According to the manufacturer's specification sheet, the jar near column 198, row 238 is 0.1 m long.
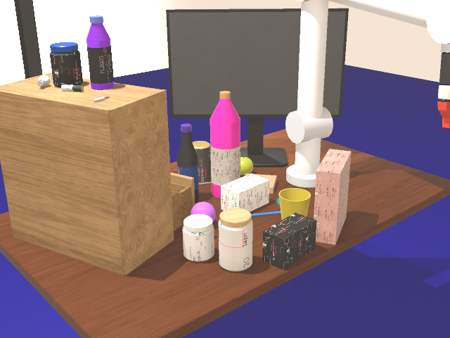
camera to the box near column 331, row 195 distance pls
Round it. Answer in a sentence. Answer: That's 1.2 m.
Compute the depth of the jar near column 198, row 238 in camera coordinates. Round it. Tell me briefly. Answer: 1.2 m.
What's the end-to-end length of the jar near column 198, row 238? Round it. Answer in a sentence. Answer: It's 0.1 m long.
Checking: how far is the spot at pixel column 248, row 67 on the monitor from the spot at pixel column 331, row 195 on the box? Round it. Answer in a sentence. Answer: I get 0.6 m.
